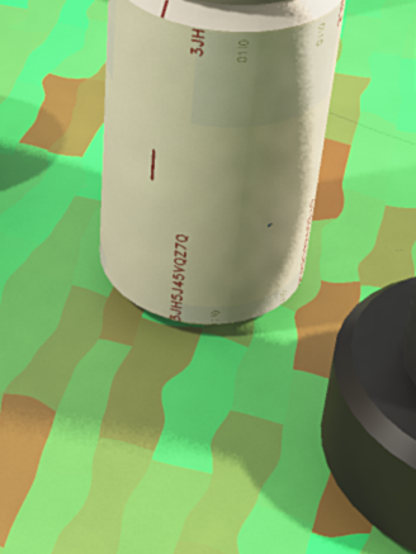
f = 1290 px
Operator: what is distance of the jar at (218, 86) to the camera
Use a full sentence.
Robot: The jar at (218, 86) is at a depth of 13 inches.
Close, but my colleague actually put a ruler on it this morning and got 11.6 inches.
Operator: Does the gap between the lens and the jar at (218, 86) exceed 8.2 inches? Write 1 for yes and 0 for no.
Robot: 1
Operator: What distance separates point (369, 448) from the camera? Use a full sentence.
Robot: Measured from the camera, point (369, 448) is 11.4 inches away.
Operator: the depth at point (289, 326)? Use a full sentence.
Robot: Point (289, 326) is at a depth of 13.9 inches.
